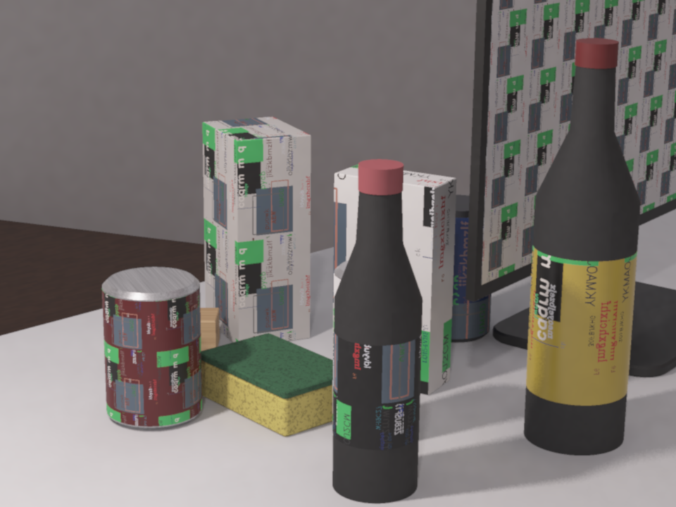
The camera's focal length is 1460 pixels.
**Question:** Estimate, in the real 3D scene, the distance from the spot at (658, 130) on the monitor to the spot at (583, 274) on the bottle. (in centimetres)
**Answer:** About 33.4 cm apart.

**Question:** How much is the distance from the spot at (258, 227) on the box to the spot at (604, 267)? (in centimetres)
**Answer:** About 34.6 cm apart.

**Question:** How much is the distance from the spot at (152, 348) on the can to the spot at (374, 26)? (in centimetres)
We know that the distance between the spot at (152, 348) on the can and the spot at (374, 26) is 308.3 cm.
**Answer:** From what you told me, 308.3 cm.

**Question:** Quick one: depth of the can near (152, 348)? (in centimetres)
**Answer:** 108.9 cm from the camera.

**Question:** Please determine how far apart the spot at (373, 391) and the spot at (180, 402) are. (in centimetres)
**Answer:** 19.9 cm

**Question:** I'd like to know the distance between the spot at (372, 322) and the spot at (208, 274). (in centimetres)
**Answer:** It comes to 40.2 cm.

